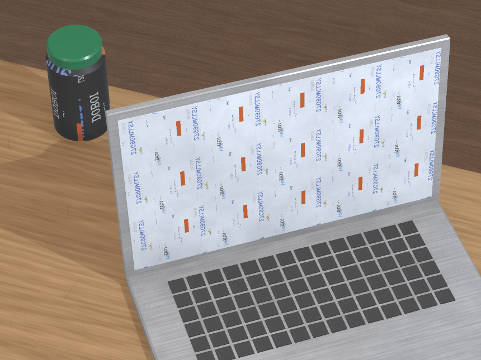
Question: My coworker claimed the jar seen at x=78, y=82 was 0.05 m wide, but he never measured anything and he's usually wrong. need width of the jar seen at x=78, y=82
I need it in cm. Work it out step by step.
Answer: Distance from the camera ≈ 159.9 cm
Endpoints: (49, 85), (107, 80)
Size in pixels = √((107 − 49)² + (85 − 80)²) = 58 px
Focal length ≈ 1510 px
Physical size = distance from the camera × size in pixels ÷ focal length = 159.9 × 58 ÷ 1510 = 6.1 cm
